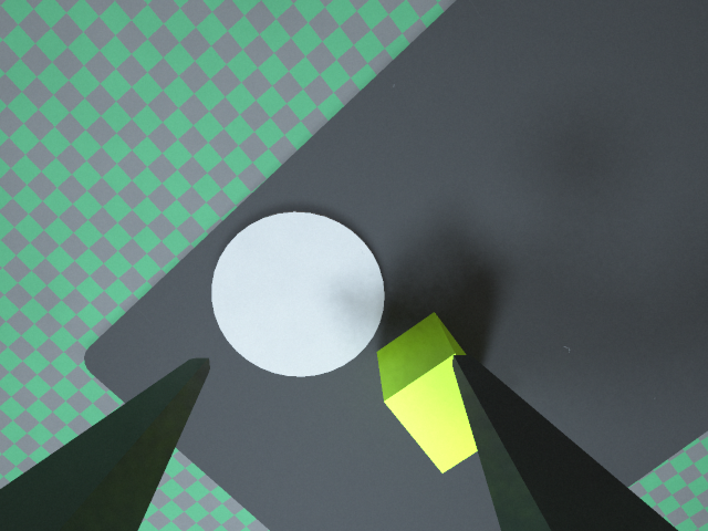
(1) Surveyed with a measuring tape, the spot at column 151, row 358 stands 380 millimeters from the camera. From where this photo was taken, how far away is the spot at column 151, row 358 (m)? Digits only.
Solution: 0.38
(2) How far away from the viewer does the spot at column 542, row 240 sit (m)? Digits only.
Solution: 0.363
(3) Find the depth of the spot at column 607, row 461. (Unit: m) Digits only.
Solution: 0.408
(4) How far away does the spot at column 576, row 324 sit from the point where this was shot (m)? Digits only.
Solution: 0.379
